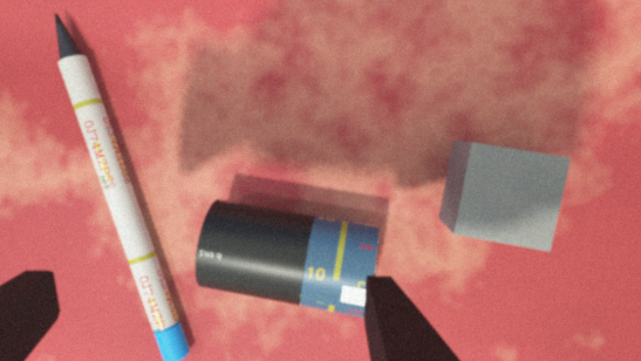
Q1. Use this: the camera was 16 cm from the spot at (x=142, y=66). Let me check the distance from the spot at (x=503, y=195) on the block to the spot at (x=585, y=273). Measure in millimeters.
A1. 50

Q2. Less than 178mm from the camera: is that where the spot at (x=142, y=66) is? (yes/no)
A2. Yes.

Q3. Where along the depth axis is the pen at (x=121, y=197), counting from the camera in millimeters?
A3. 156

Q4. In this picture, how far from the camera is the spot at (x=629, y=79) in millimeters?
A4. 149

